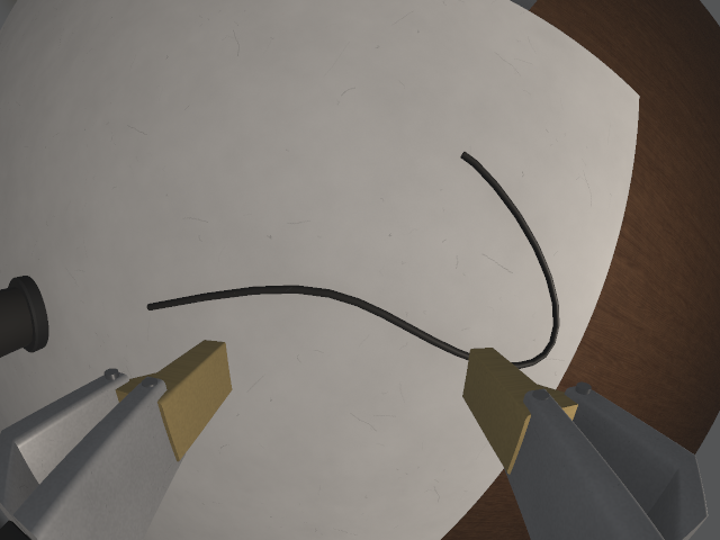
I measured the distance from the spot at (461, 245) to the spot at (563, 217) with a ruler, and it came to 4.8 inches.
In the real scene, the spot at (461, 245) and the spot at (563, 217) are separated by 4.8 inches, point to point.
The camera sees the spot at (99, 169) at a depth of 9.9 inches.
